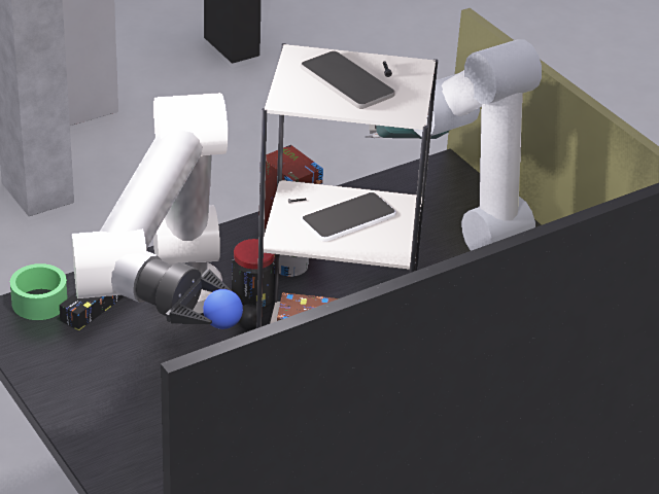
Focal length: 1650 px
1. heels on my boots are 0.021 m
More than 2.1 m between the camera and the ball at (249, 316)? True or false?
true
